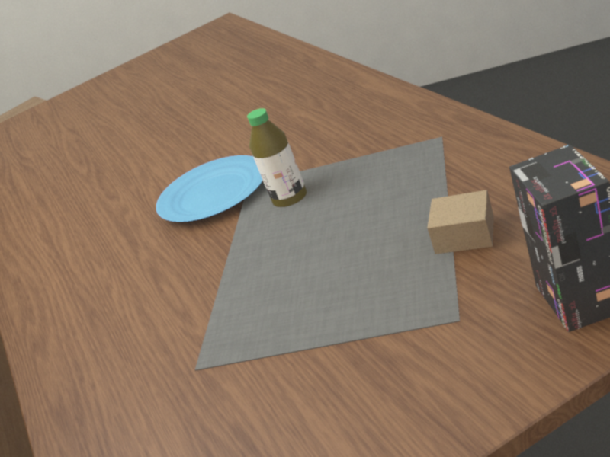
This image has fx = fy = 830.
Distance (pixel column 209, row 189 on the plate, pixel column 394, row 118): 34 cm
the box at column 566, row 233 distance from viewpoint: 81 cm
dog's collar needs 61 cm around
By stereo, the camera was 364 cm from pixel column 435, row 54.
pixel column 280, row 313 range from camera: 107 cm
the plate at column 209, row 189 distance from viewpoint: 142 cm
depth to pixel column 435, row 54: 364 cm
